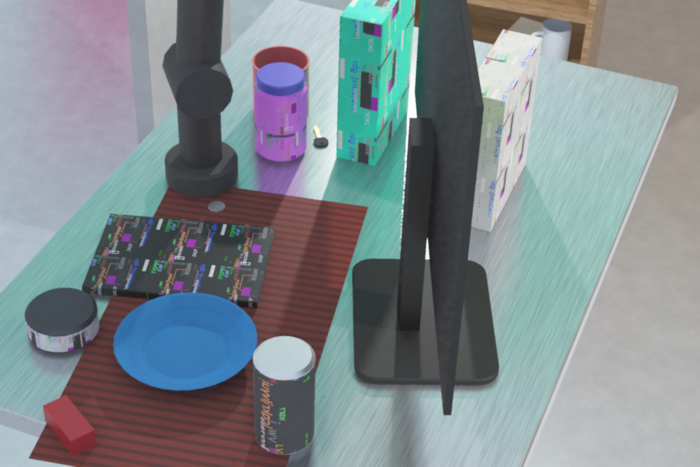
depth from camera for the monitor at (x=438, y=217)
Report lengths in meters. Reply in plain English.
The distance from the camera to the monitor at (x=438, y=217) is 1.44 meters.

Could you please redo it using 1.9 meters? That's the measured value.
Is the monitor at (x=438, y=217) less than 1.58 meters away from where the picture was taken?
No.

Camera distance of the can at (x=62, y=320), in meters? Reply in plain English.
The can at (x=62, y=320) is at a depth of 2.13 meters.

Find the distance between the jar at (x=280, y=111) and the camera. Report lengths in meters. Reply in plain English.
Along the camera's viewing axis, the jar at (x=280, y=111) is 2.48 meters out.

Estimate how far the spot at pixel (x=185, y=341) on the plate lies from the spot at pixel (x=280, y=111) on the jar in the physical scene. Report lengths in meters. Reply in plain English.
Measured point to point, the spot at pixel (x=280, y=111) on the jar and the spot at pixel (x=185, y=341) on the plate are 0.52 meters apart.

